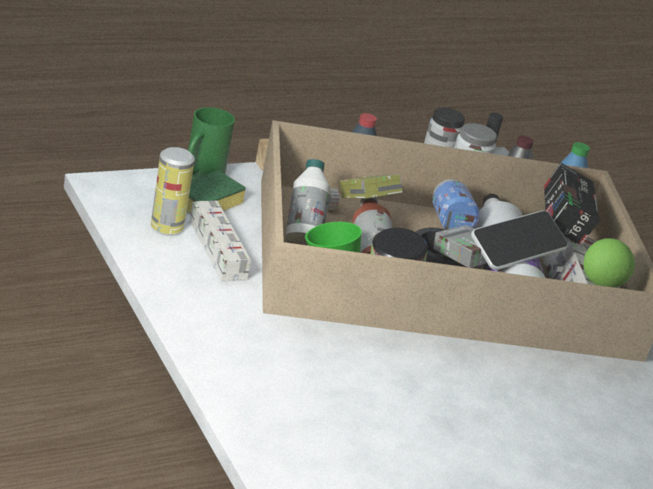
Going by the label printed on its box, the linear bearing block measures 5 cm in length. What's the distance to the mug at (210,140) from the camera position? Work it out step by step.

Real size ≈ 11.7 cm
Opposite edges: (205, 174), (215, 108)
Apparent size = sqrt((215 - 205)^2 + (174 - 108)^2) = 67 px
Focal length ≈ 1270 px
Distance from the camera = focal length * real size / apparent size = 1270 * 11.7 / 67 = 221.8 cm
